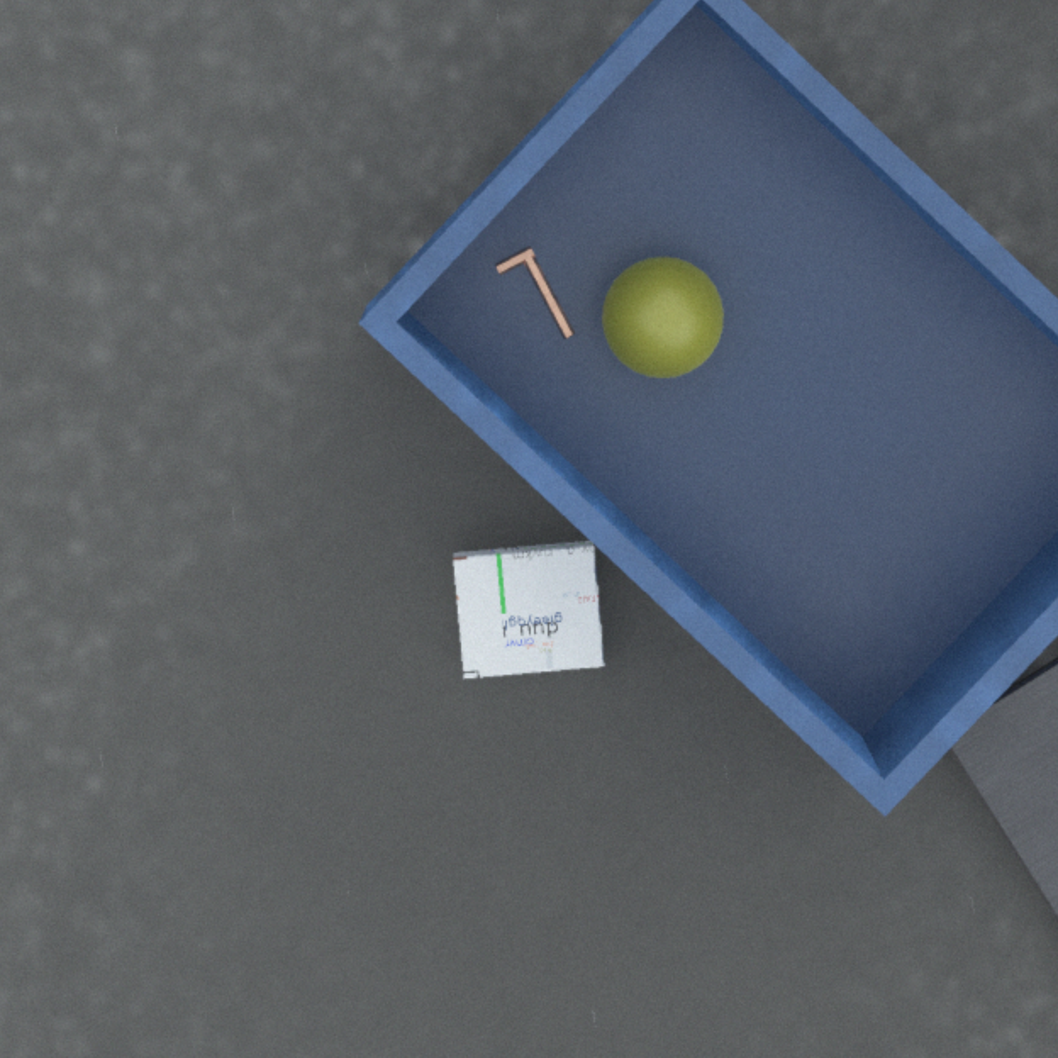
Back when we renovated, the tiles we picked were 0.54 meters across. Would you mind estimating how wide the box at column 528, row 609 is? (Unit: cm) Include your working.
Distance: about 294.5 cm
Endpoints: (458, 615), (596, 603)
Size in the image = sqrt((596 - 458)^2 + (615 - 603)^2) = 139 px
Focal length: about 5330 px
Actual size = distance * size in the image / focal length = 294.5 * 139 / 5330 = 7.7 cm
